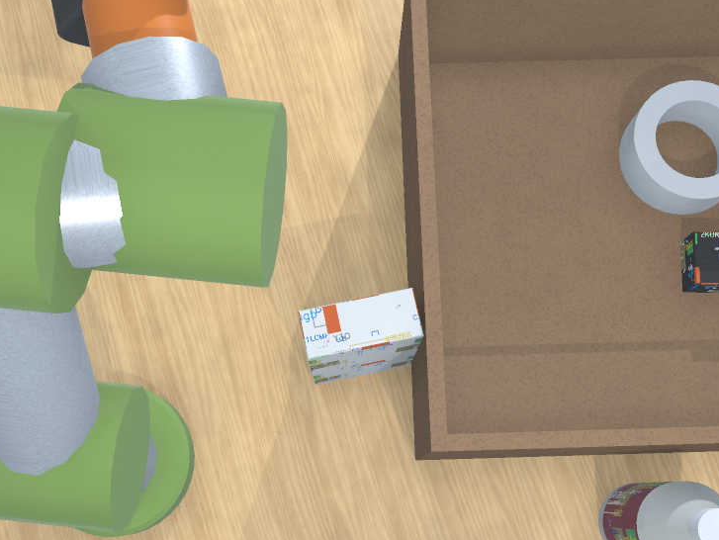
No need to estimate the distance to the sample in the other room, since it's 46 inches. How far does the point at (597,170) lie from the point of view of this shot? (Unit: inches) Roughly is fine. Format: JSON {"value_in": 35}
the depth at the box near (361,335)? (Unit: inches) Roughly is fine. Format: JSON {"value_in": 27}
